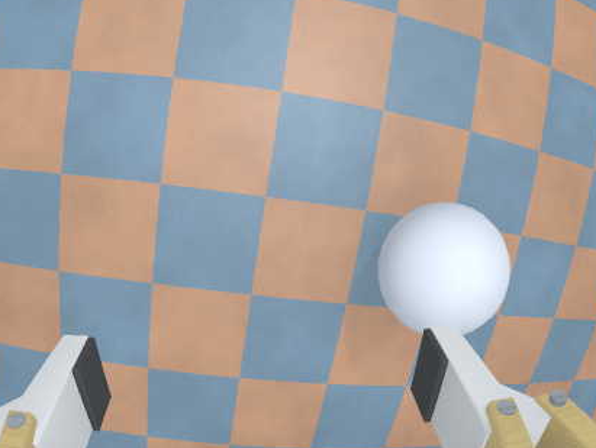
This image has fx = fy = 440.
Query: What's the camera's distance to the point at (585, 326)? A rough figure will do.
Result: Depth: 0.23 meters.
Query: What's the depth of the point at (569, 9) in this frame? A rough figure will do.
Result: Estimated at 0.18 meters.
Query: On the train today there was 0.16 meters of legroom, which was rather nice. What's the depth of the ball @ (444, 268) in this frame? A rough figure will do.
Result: About 0.14 meters from the camera.
